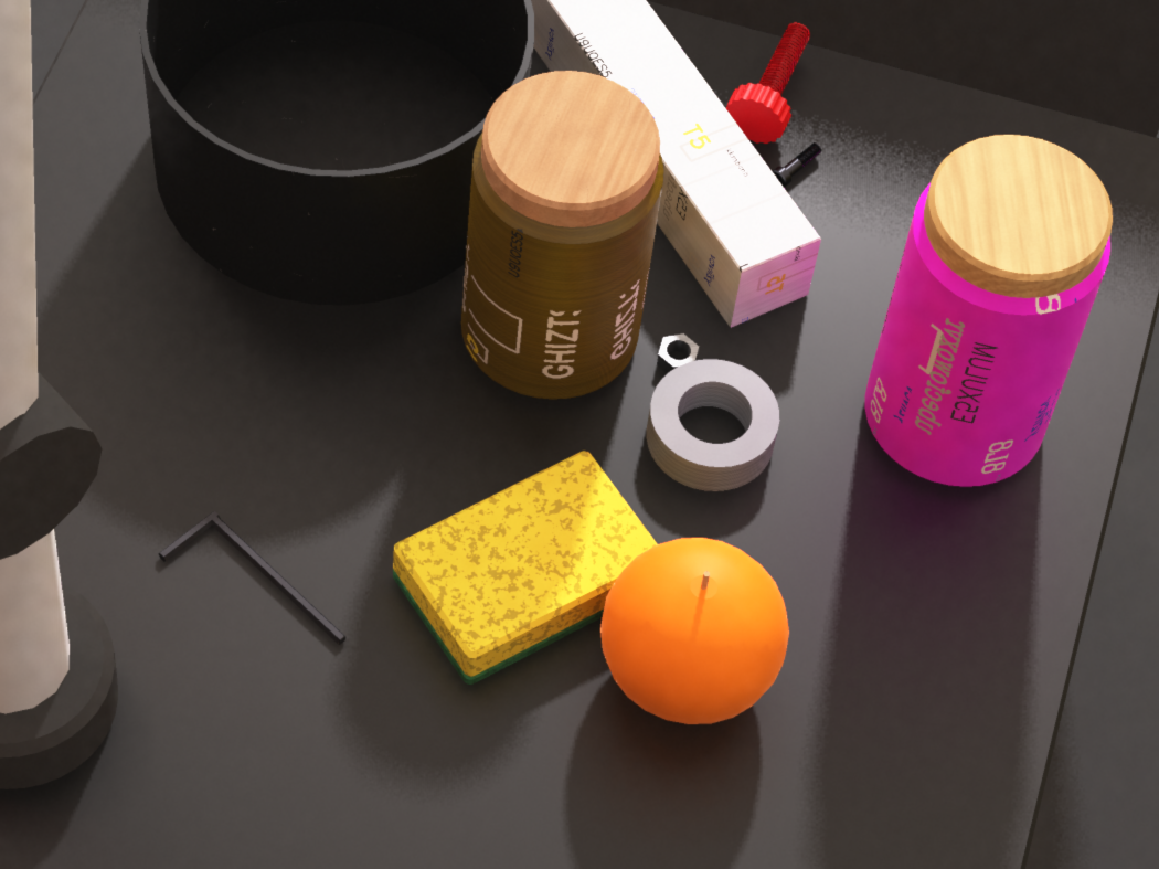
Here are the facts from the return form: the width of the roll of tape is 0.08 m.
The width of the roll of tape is 0.08 m.
